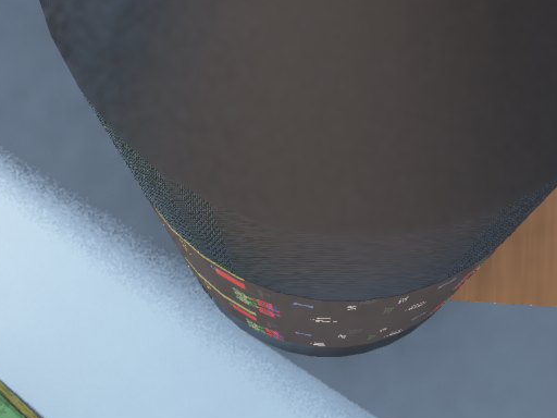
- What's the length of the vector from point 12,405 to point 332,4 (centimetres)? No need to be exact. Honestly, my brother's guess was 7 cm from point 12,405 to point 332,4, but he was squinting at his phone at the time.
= 26
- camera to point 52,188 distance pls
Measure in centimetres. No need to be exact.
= 41
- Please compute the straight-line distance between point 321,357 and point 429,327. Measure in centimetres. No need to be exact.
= 3
